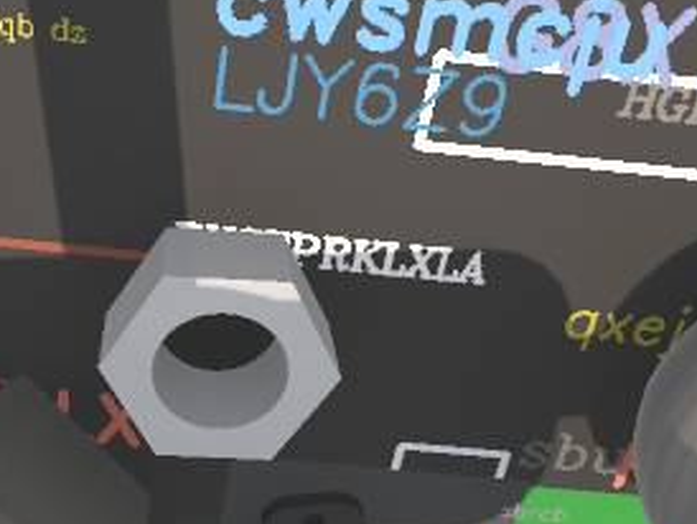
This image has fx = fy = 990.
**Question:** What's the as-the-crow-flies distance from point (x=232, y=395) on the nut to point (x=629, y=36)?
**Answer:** Roughly 7.9 centimetres in a straight line.

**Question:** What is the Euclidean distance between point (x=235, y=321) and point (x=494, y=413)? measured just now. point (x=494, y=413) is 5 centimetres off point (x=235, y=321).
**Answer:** From what you told me, 5 centimetres.

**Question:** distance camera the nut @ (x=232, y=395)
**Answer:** 16.1 centimetres.

